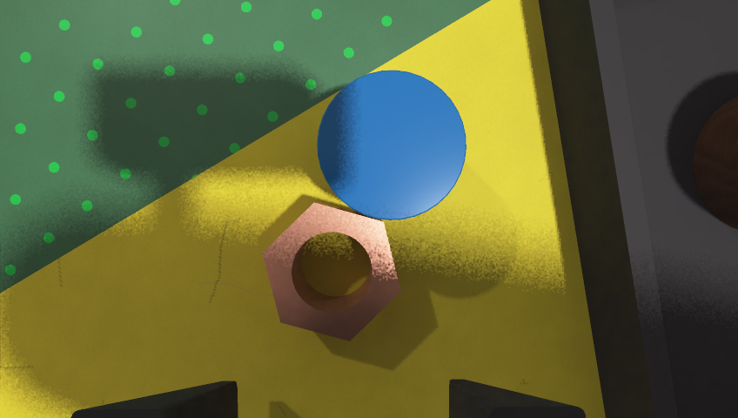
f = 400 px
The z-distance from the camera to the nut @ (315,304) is 12.8 centimetres.
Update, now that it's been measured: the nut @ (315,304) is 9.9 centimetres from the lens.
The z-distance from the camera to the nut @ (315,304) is 9.9 centimetres.
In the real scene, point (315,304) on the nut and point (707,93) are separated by 12 centimetres, point to point.
